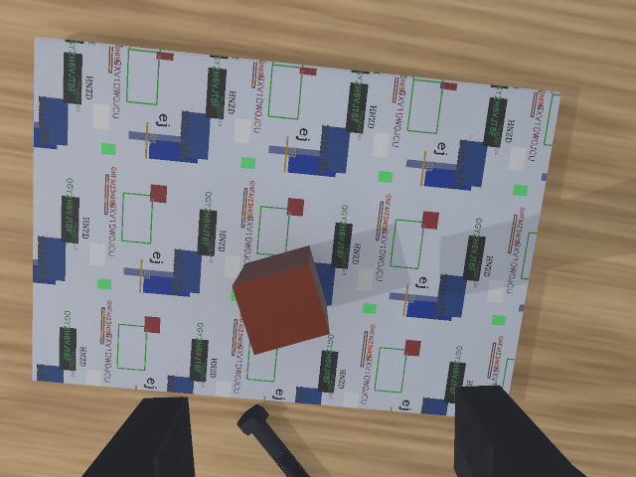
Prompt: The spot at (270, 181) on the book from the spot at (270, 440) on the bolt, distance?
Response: Approximately 0.113m.

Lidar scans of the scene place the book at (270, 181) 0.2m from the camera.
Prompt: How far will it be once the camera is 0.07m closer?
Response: Going by the figure you gave, it's 0.13m.

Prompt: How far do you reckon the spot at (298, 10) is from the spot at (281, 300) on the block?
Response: I get 0.118m.

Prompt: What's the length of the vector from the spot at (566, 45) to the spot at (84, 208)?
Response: 0.207m

